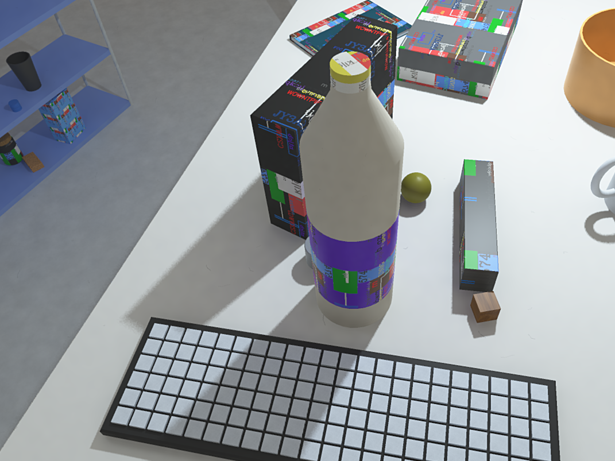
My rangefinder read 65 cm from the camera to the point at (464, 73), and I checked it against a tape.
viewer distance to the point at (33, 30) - 190.3 cm
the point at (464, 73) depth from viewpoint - 65 cm
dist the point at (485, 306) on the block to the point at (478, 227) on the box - 7.6 cm
